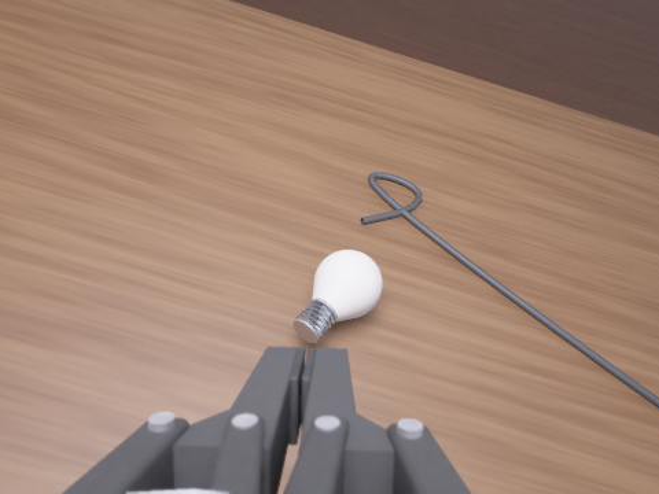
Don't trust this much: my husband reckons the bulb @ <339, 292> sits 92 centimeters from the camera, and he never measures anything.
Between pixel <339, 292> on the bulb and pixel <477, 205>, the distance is 15.4 centimeters.
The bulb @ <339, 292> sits 26 centimeters from the camera.
